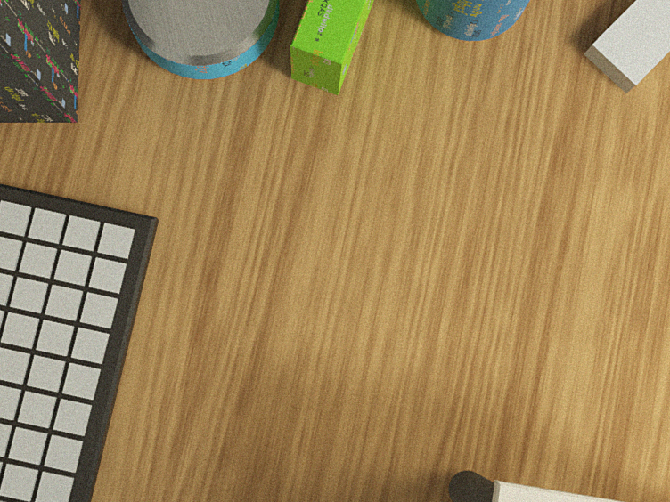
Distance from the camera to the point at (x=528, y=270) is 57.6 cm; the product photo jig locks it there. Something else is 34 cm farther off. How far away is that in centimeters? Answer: 91.6 cm
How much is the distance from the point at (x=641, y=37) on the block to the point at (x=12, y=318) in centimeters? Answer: 37.4 cm
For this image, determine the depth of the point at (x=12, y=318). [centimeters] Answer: 54.7 cm
